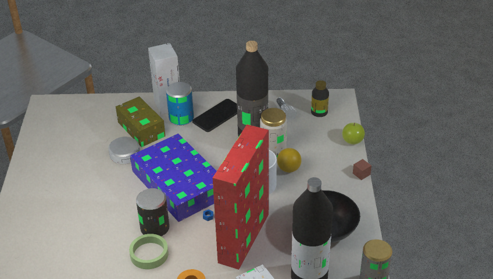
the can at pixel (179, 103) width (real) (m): 0.07
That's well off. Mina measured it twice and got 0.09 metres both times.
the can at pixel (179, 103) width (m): 0.09
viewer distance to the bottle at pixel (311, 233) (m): 2.2
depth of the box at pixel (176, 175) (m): 2.64
